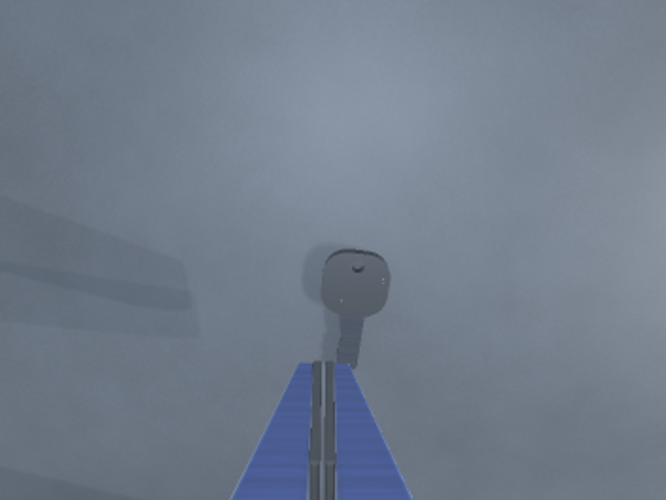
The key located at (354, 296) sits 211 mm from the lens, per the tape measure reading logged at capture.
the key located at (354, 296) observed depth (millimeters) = 211
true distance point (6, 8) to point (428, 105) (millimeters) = 154
